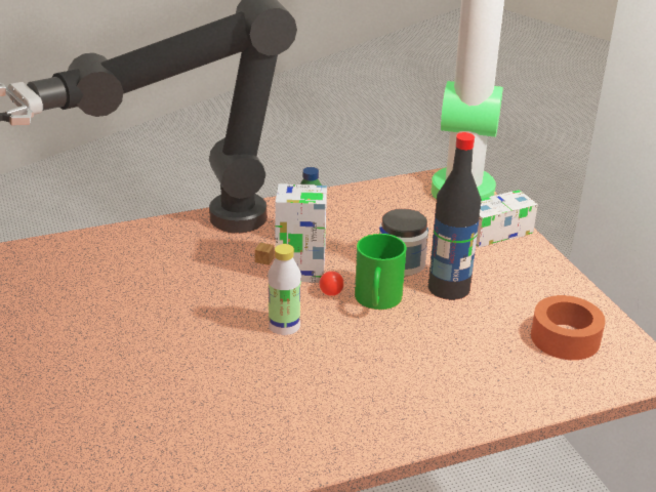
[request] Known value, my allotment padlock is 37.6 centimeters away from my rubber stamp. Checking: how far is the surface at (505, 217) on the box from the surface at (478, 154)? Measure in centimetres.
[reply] approx. 17 centimetres
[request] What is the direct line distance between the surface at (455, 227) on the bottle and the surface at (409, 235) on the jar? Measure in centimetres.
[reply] approx. 11 centimetres
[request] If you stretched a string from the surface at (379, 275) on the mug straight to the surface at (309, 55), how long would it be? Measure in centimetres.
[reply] approx. 334 centimetres
